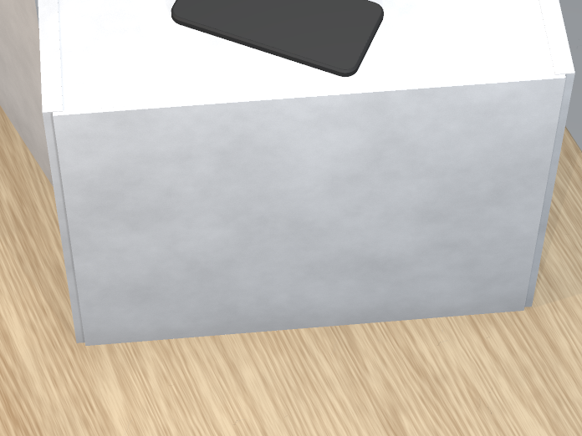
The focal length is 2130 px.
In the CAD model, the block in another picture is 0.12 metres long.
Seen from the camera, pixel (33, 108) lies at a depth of 1.9 metres.
